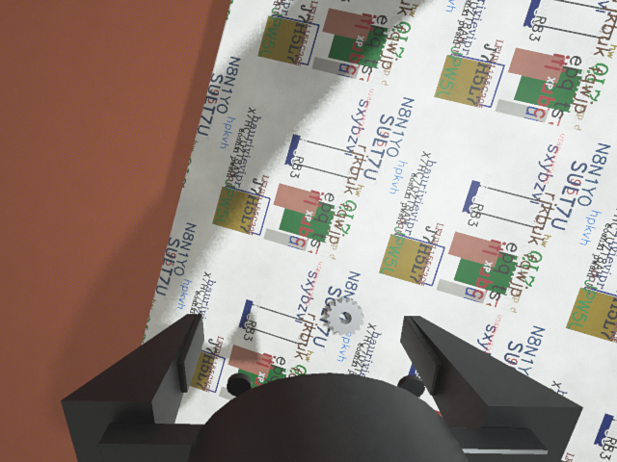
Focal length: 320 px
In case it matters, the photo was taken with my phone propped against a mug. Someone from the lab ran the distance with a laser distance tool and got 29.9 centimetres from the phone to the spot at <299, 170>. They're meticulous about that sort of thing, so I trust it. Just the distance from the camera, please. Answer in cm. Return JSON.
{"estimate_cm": 29.9}

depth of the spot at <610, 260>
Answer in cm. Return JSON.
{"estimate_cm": 30.5}

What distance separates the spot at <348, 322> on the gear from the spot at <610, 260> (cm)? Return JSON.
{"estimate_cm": 22.7}

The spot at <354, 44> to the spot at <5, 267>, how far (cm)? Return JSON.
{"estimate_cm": 149.7}

